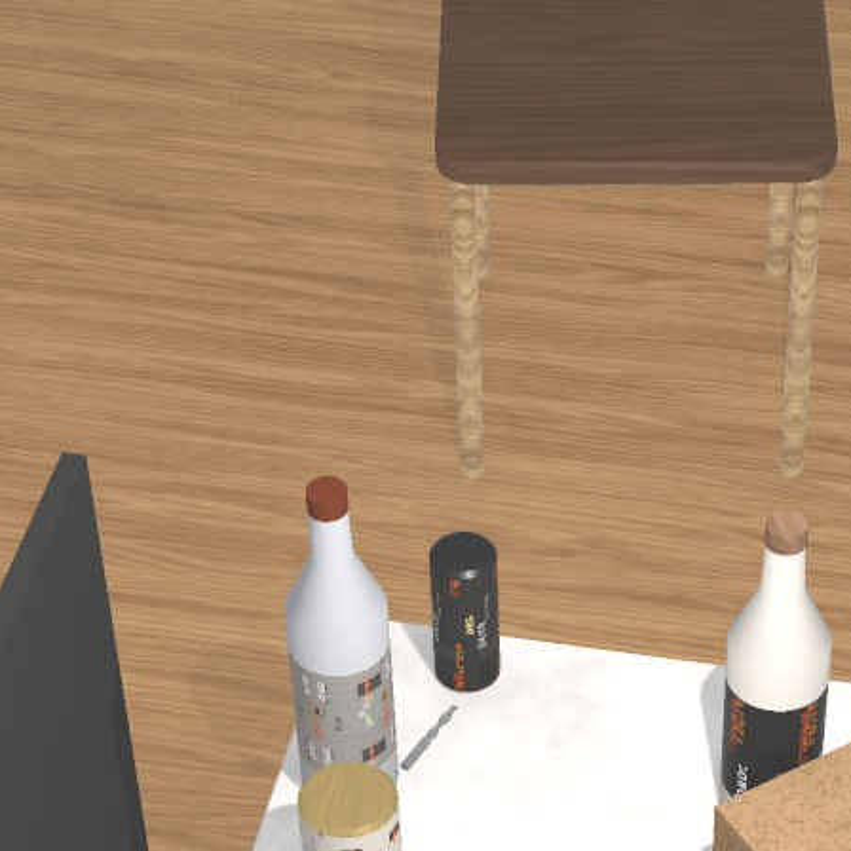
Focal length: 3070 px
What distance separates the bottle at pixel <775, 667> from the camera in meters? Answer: approx. 2.21 meters
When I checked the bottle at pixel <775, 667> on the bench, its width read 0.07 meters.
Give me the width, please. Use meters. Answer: 0.07 meters
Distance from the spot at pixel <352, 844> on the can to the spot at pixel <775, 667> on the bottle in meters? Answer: approx. 0.31 meters
